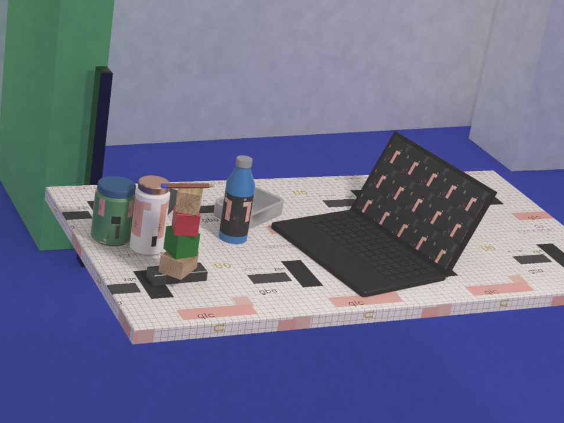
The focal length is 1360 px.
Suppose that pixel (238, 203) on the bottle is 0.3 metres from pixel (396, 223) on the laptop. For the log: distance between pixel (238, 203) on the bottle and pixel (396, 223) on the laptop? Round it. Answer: It's 0.3 metres.
